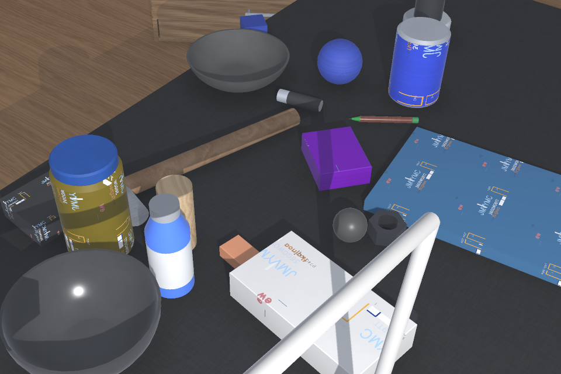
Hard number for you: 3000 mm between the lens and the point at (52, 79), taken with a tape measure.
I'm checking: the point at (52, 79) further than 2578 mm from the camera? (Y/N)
Y
